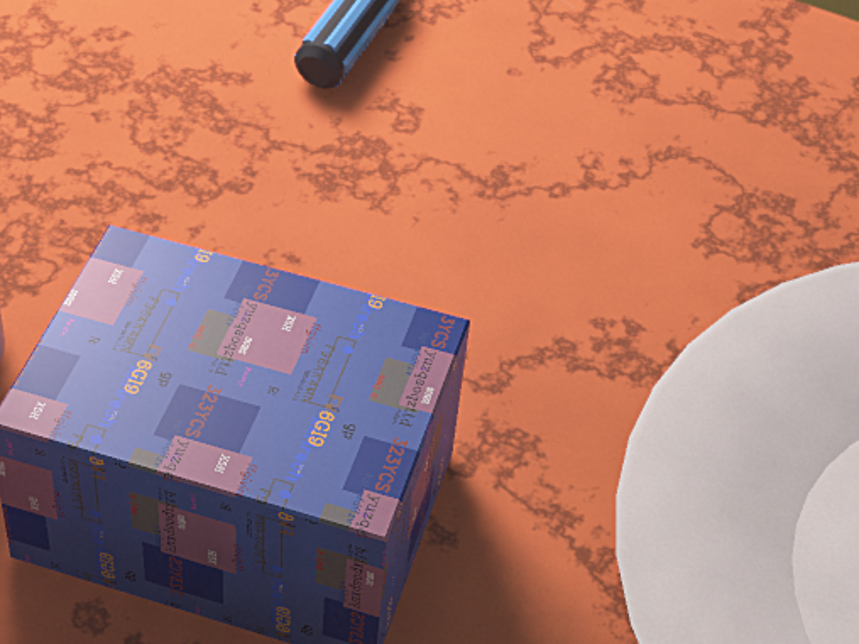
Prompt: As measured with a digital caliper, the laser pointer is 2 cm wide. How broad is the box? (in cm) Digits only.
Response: 12.3

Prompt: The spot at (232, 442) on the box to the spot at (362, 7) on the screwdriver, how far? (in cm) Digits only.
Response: 24.5

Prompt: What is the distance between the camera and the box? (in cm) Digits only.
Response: 45.7

